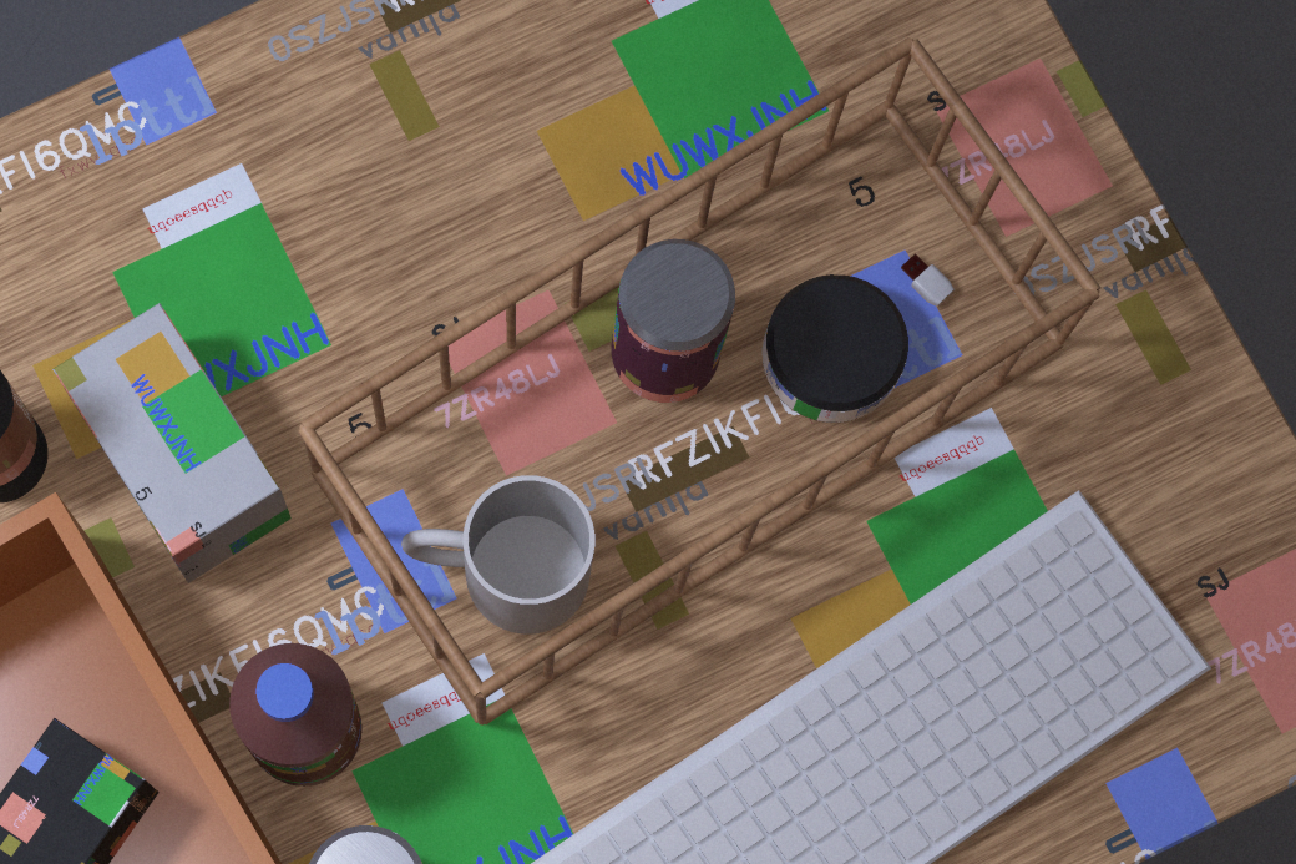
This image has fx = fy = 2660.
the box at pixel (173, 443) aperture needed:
0.07 m
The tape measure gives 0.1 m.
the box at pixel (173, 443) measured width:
0.1 m
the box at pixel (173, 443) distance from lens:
2.12 m
